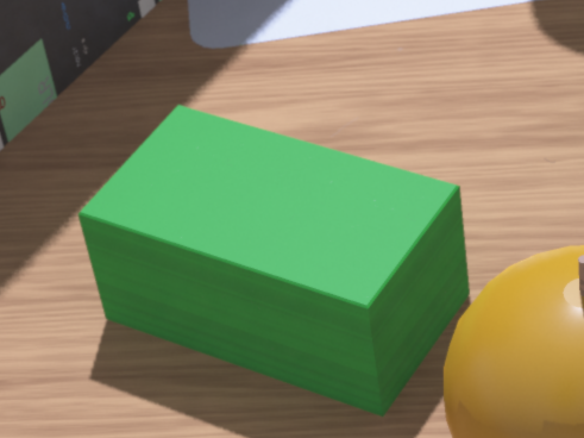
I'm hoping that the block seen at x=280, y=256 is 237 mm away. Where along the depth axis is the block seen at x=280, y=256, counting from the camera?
488 mm
